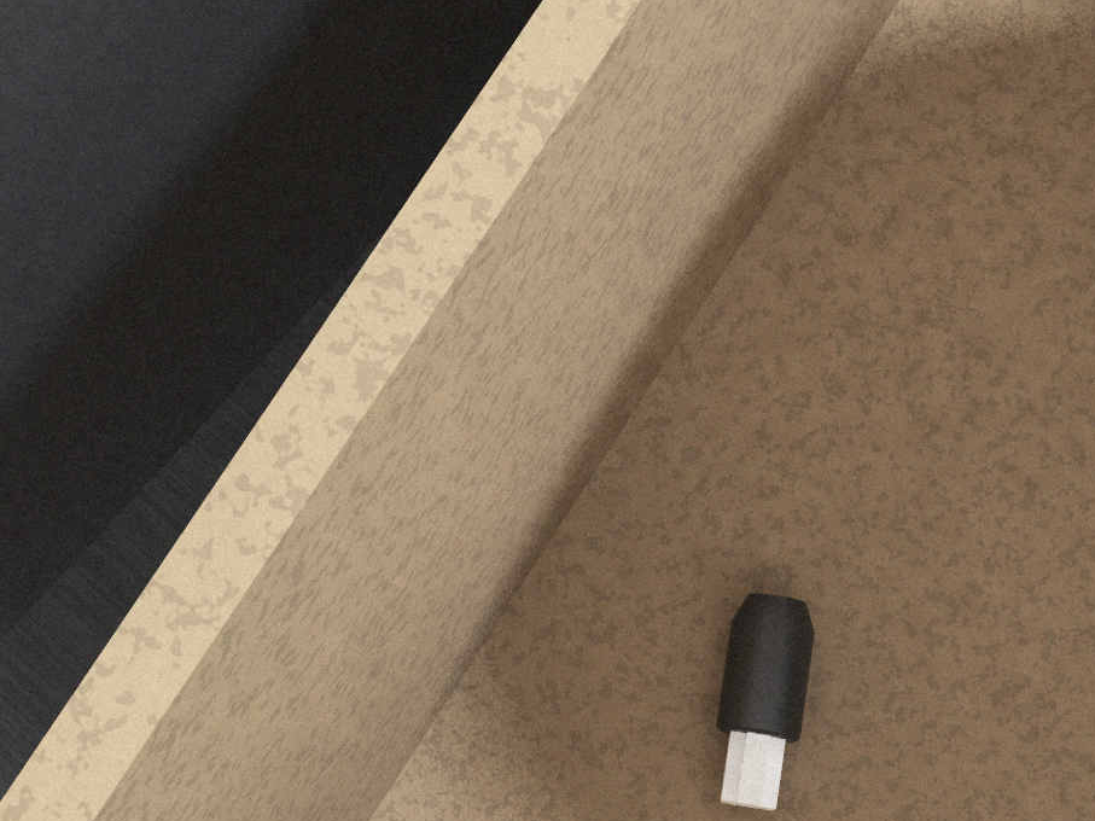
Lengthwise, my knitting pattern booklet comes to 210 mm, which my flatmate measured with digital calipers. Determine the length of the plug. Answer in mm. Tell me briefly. About 45 mm, I think.
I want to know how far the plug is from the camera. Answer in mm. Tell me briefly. Maybe 466 mm.
